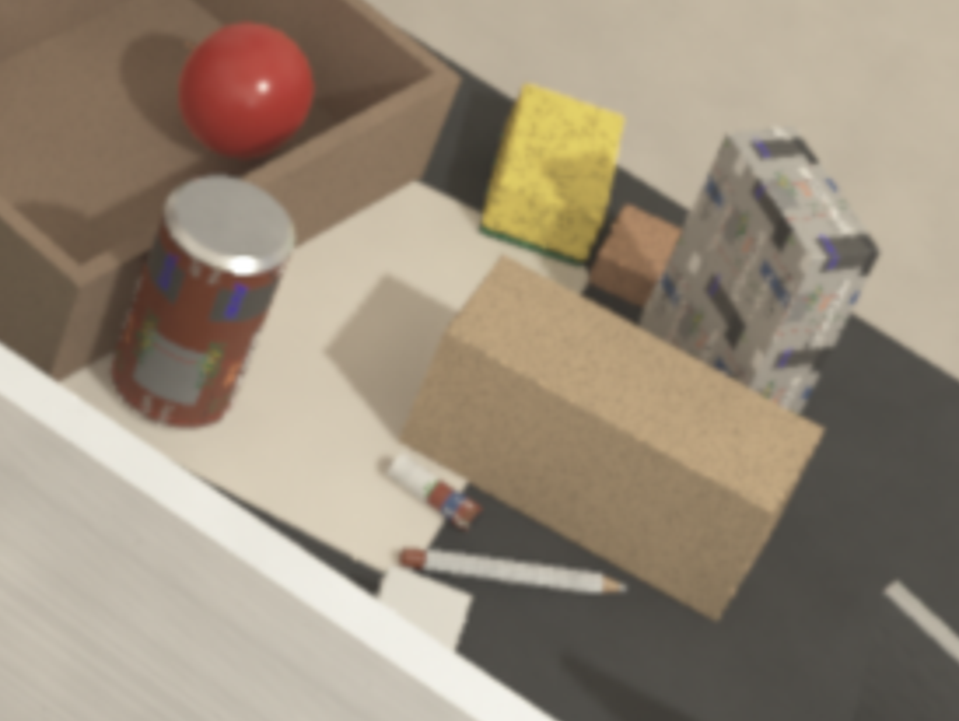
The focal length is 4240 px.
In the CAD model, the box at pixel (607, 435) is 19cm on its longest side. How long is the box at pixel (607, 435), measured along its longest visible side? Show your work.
Actual size: about 19.0 cm (given)
Answer: 19.0 cm
